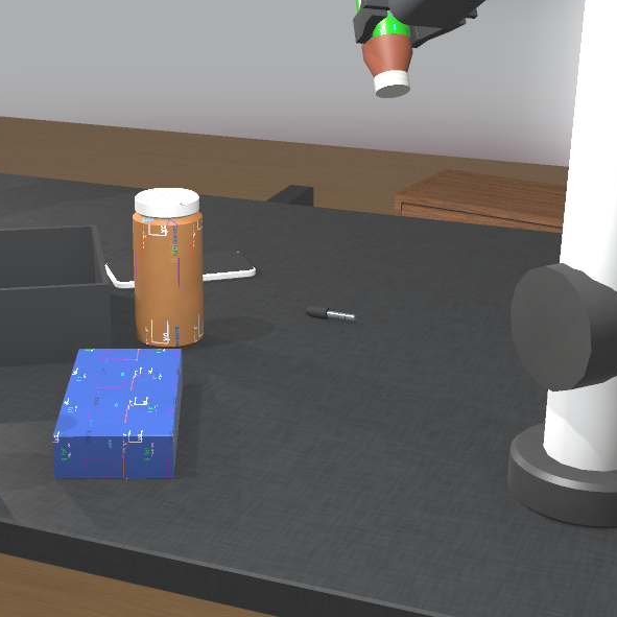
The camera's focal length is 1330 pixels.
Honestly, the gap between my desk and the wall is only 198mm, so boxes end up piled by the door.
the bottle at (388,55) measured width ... 41mm
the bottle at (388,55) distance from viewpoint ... 1133mm
